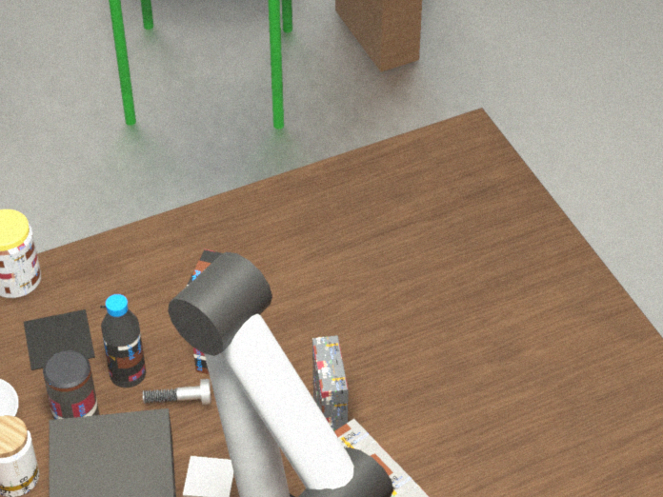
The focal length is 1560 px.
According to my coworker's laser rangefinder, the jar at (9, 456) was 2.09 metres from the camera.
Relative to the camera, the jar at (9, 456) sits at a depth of 2.09 metres.
